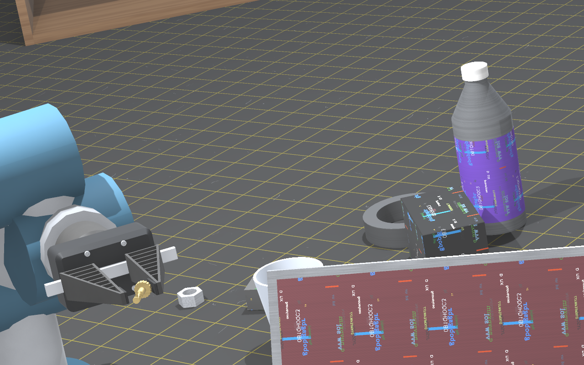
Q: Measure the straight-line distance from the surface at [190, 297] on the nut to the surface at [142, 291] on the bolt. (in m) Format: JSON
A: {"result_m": 0.61}
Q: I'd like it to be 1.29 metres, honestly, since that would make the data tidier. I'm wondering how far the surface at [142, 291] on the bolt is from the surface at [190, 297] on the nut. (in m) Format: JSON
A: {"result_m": 0.61}
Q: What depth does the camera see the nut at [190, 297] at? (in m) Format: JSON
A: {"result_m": 2.41}
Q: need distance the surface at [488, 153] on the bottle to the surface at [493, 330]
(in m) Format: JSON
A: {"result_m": 0.57}
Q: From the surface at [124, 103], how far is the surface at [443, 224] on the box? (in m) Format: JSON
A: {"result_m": 0.97}
